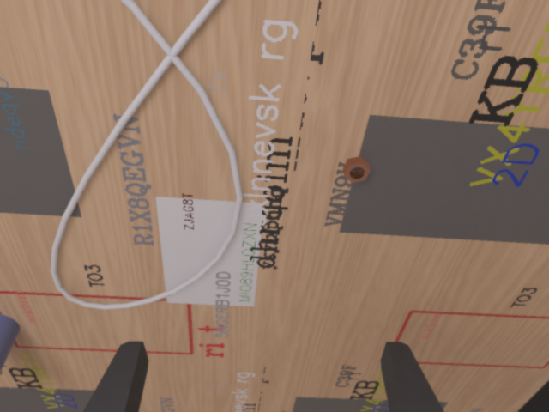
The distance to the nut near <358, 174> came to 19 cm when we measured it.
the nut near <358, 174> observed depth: 19 cm
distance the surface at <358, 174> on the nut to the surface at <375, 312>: 10.3 cm
